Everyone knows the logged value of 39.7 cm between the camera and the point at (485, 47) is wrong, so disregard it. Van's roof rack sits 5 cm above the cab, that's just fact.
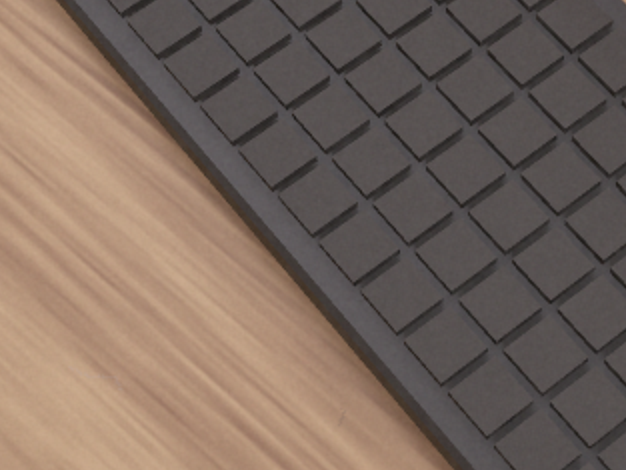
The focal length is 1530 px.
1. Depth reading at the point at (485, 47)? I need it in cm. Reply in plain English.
That's 45.1cm.
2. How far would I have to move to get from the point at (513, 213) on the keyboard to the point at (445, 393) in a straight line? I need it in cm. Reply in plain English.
Around 5.6cm, point to point.
